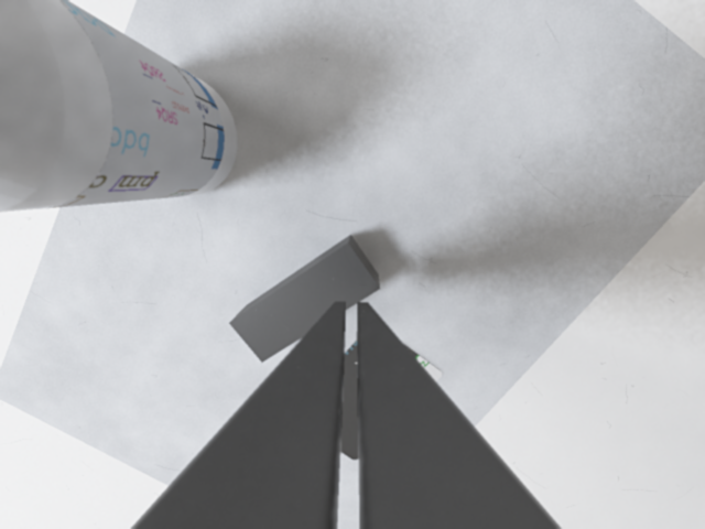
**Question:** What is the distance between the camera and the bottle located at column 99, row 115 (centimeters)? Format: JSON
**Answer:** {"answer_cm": 7.8}

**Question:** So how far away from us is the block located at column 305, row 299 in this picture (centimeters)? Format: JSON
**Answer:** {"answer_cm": 15.3}

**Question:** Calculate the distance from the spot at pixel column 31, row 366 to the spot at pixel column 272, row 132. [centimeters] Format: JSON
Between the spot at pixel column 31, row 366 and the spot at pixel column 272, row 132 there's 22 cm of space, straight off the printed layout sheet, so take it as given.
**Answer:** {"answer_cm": 22}

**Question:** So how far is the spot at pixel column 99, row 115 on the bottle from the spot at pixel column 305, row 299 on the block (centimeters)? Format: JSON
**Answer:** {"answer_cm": 10.3}

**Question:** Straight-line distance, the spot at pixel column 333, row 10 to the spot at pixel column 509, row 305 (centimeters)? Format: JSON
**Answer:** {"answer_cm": 17.5}

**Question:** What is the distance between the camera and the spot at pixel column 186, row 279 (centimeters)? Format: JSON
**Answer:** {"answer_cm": 18.4}

